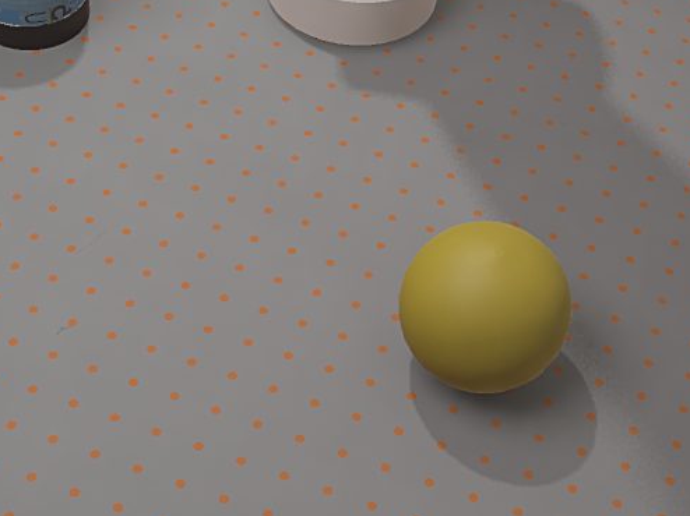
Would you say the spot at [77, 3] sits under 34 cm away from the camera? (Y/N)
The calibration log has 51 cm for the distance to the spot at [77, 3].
N
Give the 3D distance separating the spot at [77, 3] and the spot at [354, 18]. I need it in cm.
about 11 cm
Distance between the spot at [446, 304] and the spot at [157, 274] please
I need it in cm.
about 11 cm
